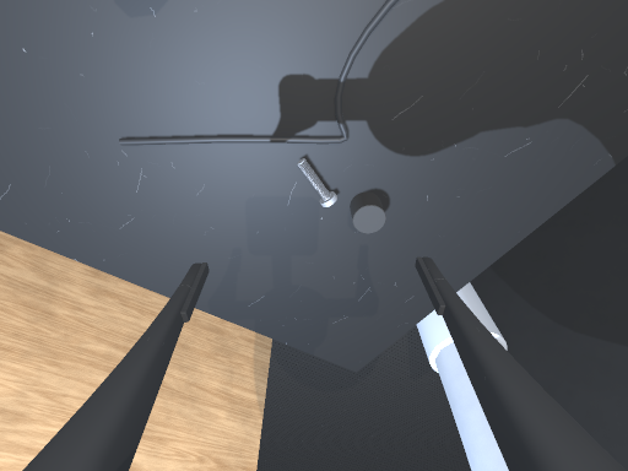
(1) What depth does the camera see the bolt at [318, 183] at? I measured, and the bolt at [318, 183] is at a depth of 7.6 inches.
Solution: 7.6 inches from the camera.
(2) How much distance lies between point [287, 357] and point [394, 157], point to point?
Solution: I get 44.3 inches.
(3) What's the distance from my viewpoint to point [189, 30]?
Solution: That's 6.1 inches.
